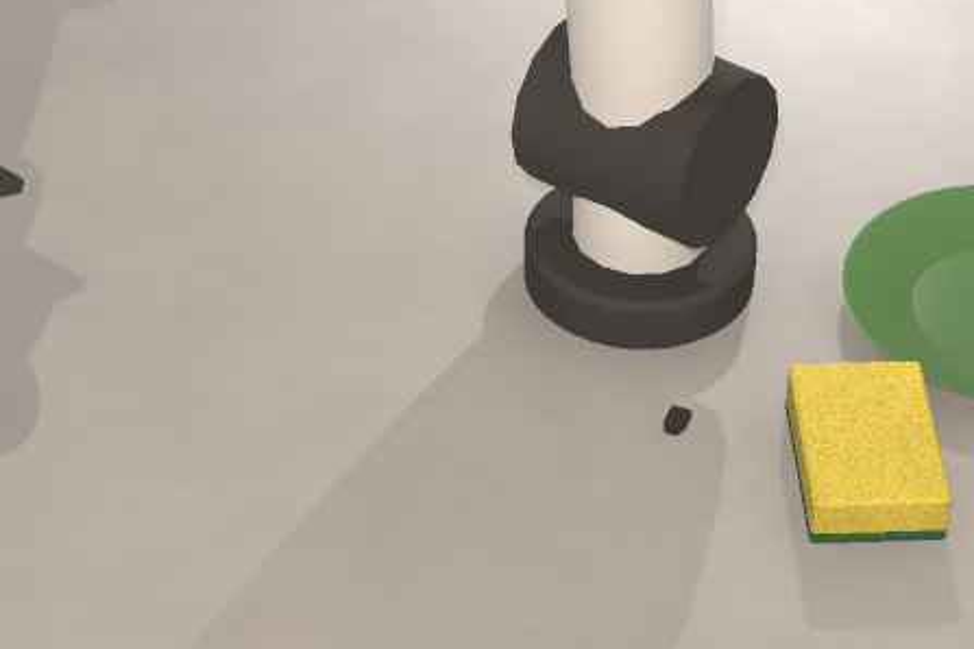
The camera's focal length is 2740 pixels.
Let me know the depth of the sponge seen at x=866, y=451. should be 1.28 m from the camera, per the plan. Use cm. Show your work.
True size ≈ 7.5 cm
Endpoints: (795, 464), (935, 440)
Apparent size = √((935 − 795)² + (464 − 440)²) = 142 px
Distance = focal length × true size ÷ apparent size = 2740 × 7.5 ÷ 142 = 144.7 cm
